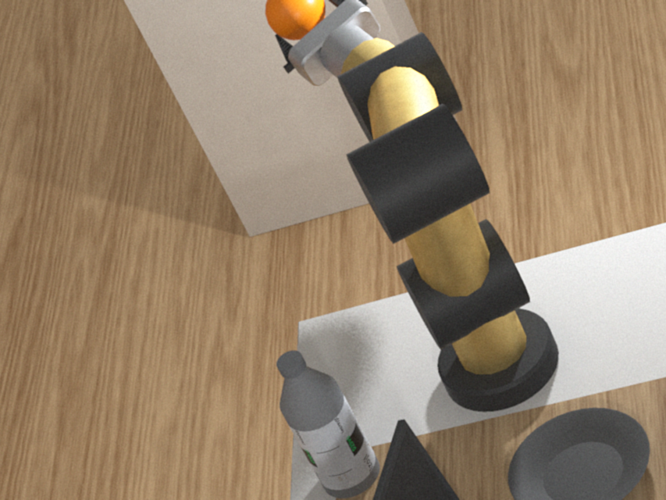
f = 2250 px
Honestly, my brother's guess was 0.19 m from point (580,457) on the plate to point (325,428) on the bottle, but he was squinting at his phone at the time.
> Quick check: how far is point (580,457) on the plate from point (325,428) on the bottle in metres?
0.28 m.
